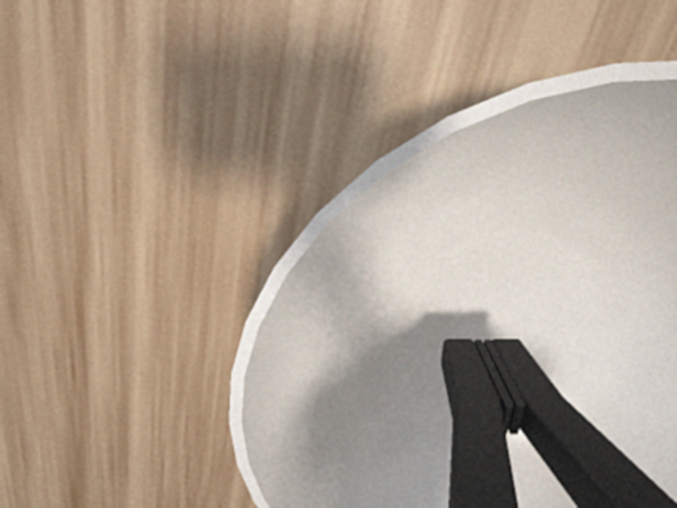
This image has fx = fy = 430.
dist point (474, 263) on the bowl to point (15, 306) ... 16.1 centimetres.
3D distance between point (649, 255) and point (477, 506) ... 10.6 centimetres.
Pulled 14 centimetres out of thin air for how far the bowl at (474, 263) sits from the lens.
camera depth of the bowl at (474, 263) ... 14.5 centimetres.
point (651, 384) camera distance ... 15.5 centimetres.
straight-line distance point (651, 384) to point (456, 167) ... 11.6 centimetres.
